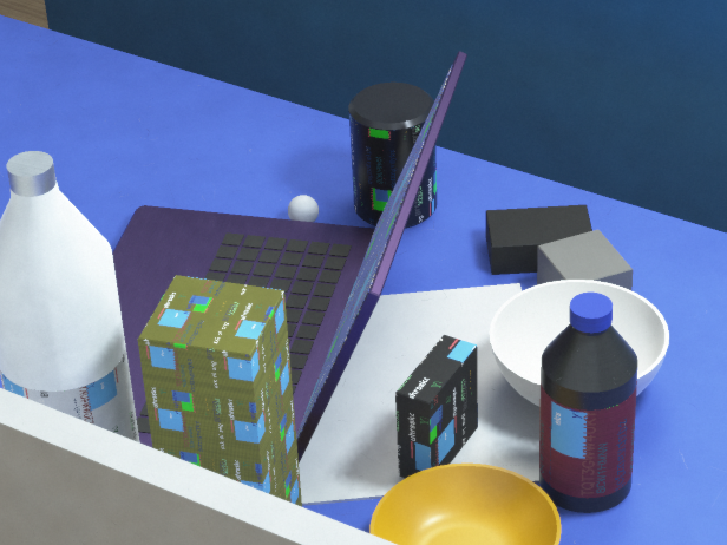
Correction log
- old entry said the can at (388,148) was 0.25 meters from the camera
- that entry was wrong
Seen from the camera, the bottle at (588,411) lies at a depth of 1.44 meters.
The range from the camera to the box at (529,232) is 1.74 meters.
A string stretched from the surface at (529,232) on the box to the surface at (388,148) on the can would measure 0.14 meters.
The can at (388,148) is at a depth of 1.74 meters.
